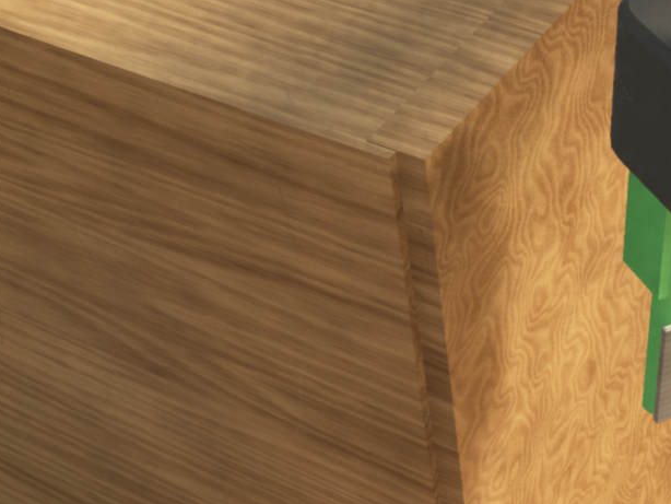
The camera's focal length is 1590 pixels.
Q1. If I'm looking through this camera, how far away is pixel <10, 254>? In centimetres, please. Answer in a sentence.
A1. It's about 56.2 cm away.

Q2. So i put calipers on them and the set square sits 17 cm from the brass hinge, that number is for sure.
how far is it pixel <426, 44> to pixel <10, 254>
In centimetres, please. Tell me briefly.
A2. approx 19.1 cm

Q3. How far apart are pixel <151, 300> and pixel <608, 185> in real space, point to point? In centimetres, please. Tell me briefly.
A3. Around 15.4 cm.

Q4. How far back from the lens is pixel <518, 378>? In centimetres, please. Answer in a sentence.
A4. Pixel <518, 378> sits about 50.3 cm away.

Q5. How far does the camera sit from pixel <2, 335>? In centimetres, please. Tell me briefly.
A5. About 60.7 cm from the camera.

